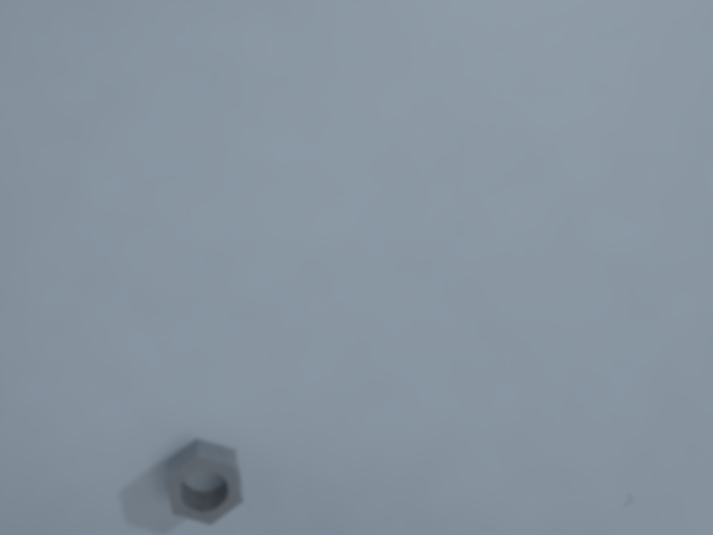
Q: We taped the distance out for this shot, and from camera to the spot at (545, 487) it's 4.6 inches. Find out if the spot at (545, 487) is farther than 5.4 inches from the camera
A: no
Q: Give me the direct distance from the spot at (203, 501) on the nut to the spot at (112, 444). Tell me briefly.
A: Straight line: 0.4 inches.
